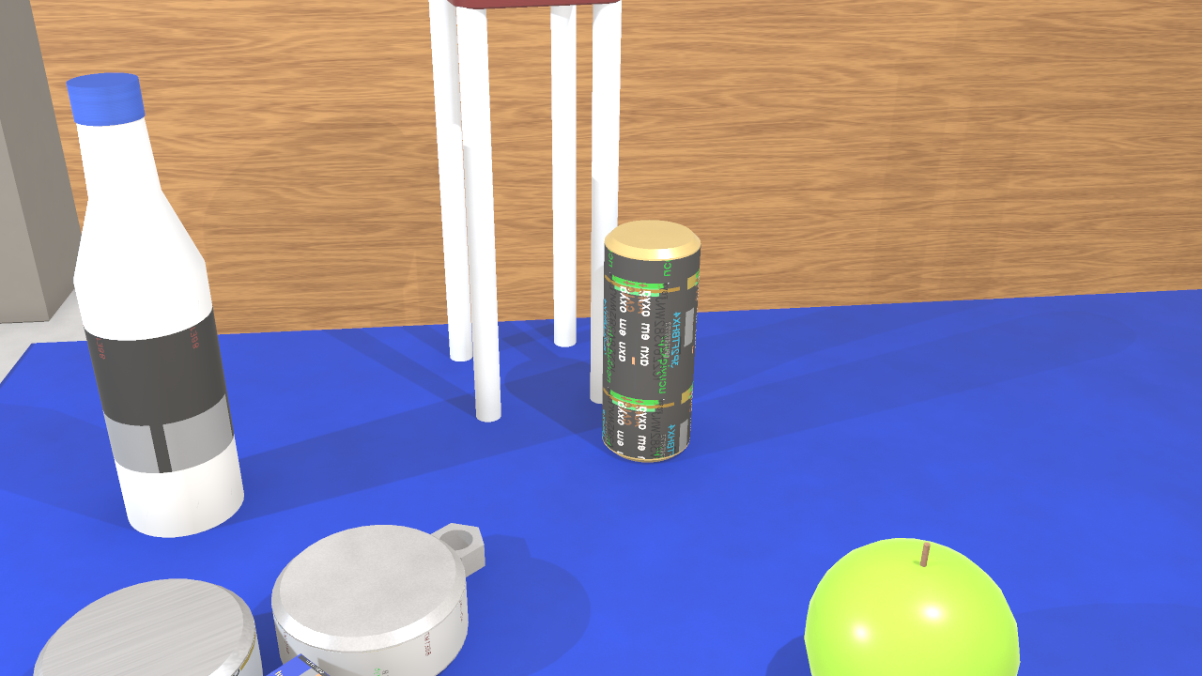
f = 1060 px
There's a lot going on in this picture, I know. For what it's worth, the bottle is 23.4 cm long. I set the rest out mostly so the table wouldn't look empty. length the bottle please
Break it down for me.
True span = 23.4 cm (from the question)
No estimate is needed, so the answer is 23.4 cm.
